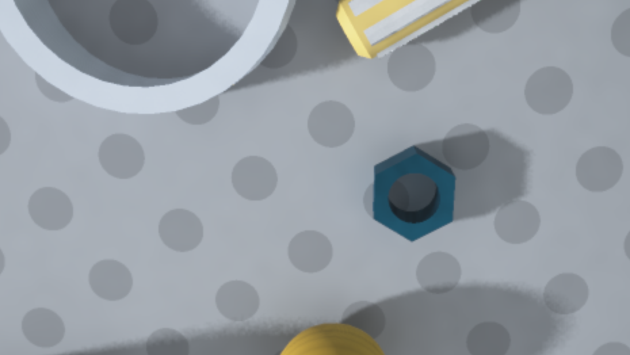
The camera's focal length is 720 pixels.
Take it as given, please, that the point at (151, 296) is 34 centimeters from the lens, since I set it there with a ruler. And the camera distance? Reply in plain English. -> It's 34 centimeters.
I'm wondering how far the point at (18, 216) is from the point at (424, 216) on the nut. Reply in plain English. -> Straight line: 18.4 centimeters.
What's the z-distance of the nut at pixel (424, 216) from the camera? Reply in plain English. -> Depth: 31.1 centimeters.
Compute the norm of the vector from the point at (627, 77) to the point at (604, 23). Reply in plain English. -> I get 2.5 centimeters.
